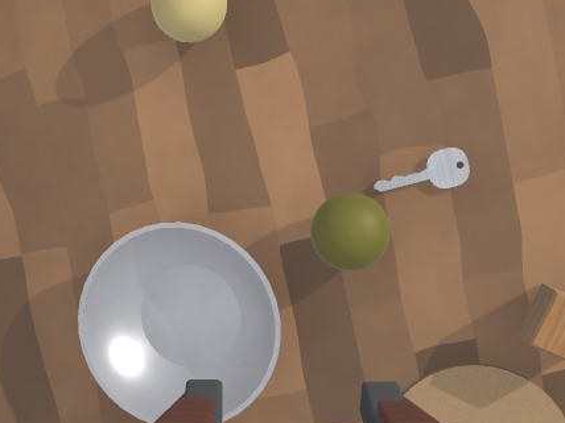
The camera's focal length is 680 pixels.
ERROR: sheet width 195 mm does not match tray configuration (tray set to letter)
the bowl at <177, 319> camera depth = 407 mm.
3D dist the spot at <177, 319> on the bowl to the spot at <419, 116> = 184 mm.
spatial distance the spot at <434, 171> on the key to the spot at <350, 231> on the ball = 66 mm.
